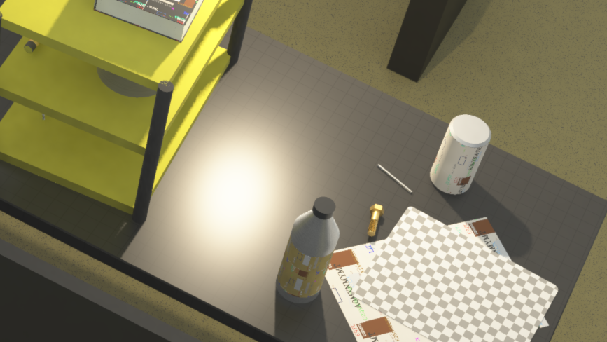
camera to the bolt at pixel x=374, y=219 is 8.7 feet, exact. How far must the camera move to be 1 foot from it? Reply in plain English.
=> That would be 7.7 feet.
